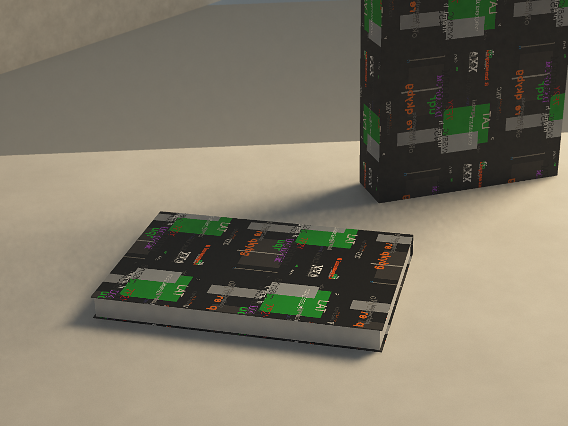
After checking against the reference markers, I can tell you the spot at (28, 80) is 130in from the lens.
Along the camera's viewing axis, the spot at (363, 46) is 30.9in out.
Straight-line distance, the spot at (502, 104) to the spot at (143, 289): 12.2in.
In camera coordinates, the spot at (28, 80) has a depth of 130in.
